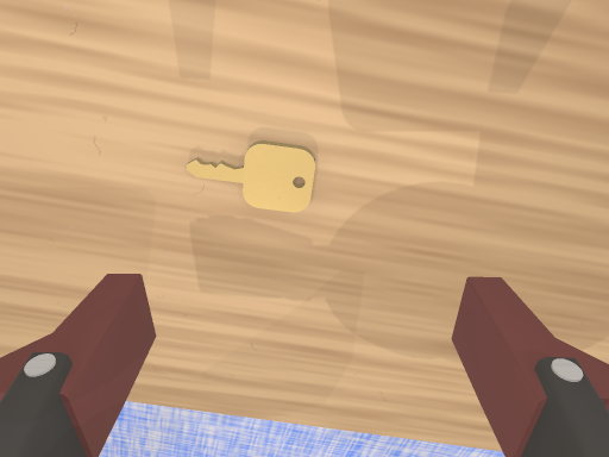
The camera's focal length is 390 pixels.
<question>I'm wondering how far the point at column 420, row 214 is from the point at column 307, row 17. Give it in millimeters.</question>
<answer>roughly 71 mm</answer>
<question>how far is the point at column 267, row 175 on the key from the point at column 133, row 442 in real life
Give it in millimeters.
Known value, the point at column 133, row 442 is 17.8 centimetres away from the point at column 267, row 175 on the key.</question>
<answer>178 mm</answer>
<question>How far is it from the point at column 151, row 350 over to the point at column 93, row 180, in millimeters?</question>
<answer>roughly 81 mm</answer>
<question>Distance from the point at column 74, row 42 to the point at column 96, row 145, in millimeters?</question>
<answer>roughly 30 mm</answer>
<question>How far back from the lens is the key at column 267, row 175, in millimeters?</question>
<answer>roughly 126 mm</answer>
